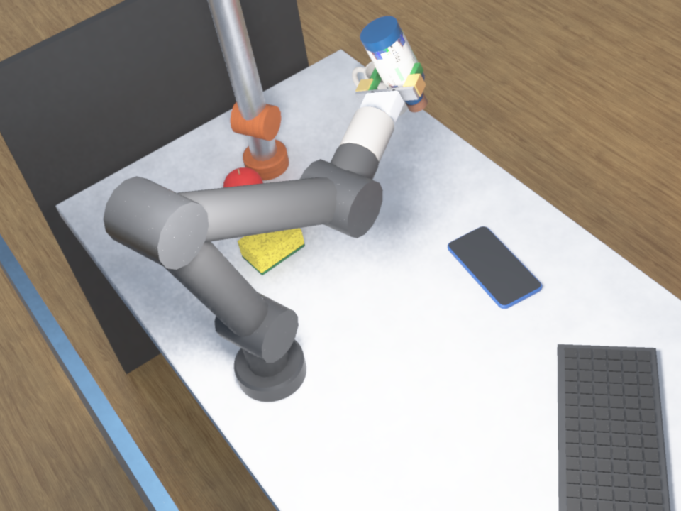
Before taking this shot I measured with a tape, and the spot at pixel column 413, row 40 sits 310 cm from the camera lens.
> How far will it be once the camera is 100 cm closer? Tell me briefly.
That would be 210 cm.
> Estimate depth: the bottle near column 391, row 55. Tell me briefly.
Measured from the camera, the bottle near column 391, row 55 is 131.8 cm away.
